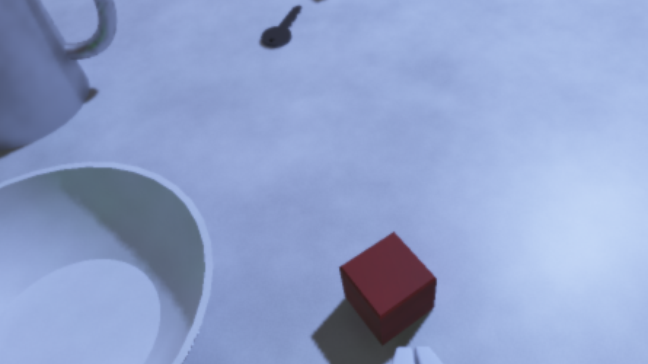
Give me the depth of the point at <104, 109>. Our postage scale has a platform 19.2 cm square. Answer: About 32.9 cm from the camera.
